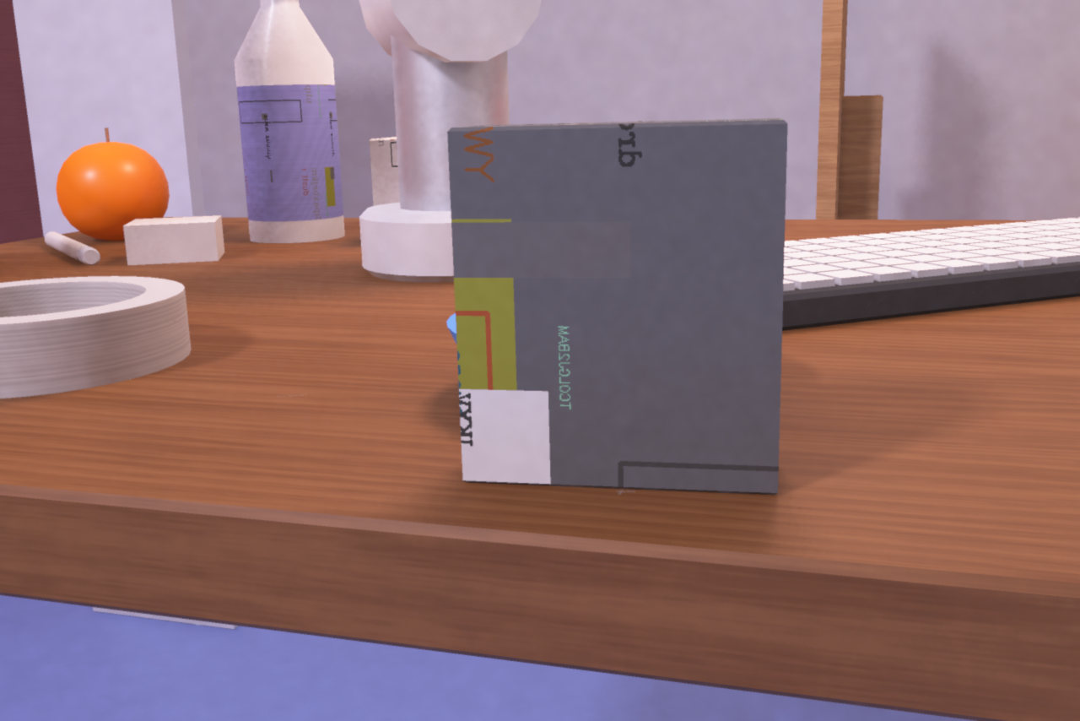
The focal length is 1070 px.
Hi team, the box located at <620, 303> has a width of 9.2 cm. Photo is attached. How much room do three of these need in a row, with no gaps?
27.6 cm
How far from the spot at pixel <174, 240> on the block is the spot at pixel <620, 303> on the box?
61.4 cm
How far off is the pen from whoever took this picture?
85.1 cm
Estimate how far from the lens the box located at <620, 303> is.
29.8 cm
